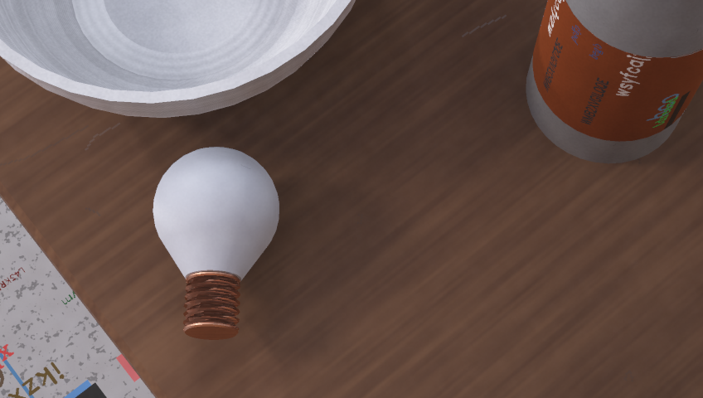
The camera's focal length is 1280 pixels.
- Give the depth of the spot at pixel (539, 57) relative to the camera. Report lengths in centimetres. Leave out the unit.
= 33
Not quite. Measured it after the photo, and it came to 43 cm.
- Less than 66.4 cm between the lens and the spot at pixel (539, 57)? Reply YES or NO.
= YES
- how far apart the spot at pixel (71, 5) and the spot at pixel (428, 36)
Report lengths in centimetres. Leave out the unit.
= 13.1
